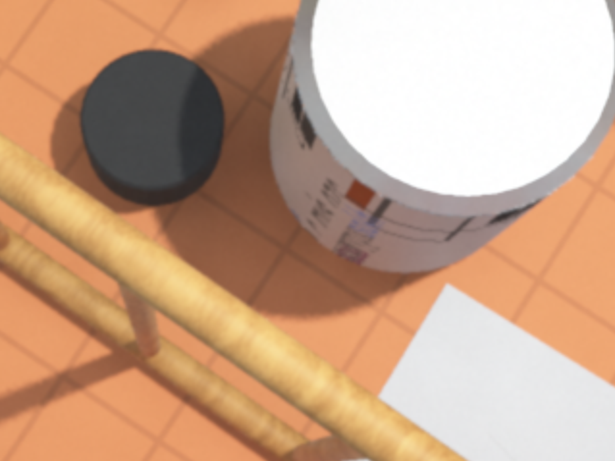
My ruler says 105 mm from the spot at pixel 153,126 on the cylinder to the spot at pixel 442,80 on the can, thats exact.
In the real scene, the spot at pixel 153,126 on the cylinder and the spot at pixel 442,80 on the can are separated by 105 mm, point to point.
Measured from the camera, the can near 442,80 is 369 mm away.
